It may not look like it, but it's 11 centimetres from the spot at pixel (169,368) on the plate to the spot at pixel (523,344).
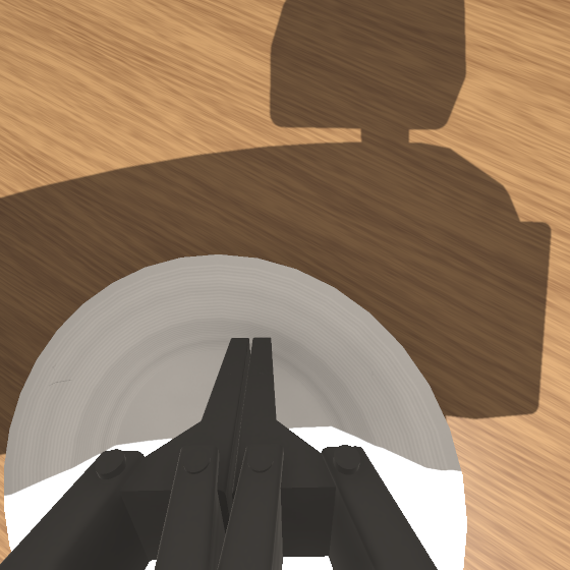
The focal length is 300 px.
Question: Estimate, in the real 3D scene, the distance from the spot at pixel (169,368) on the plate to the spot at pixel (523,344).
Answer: 11 centimetres

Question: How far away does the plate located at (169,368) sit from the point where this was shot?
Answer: 10 centimetres

